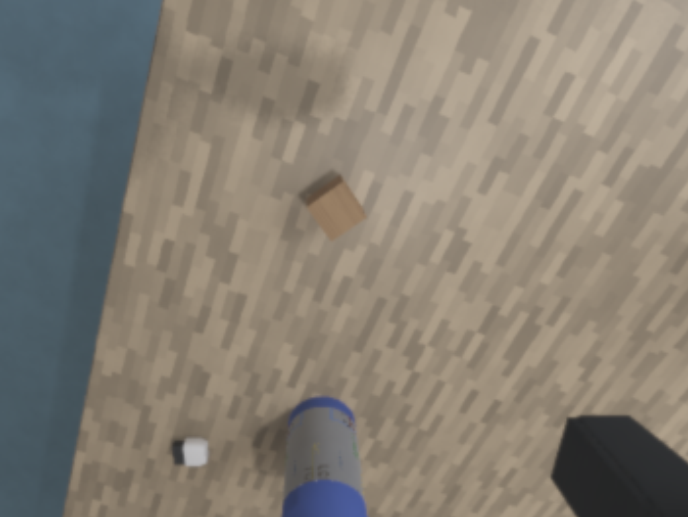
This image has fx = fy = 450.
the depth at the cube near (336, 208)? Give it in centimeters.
30.5 centimetres.

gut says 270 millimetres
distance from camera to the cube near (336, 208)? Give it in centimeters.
30.5 centimetres.

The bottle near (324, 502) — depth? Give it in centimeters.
28.6 centimetres.

